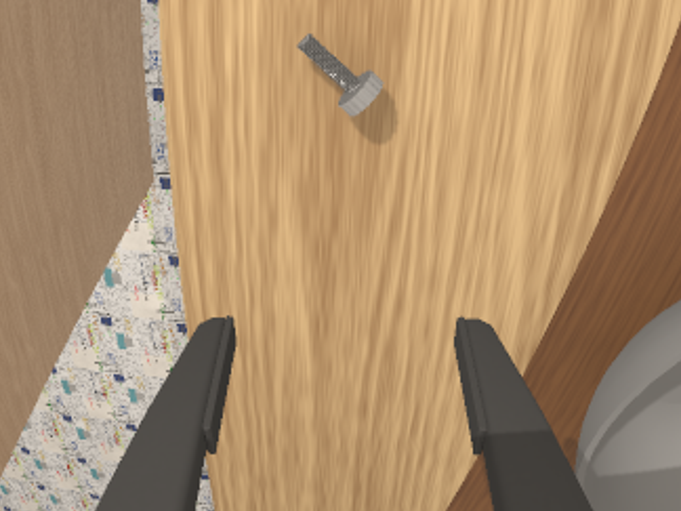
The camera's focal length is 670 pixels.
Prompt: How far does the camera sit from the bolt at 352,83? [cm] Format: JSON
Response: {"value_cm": 19}

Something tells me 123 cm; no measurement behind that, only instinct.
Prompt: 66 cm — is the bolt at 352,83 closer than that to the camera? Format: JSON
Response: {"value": true}

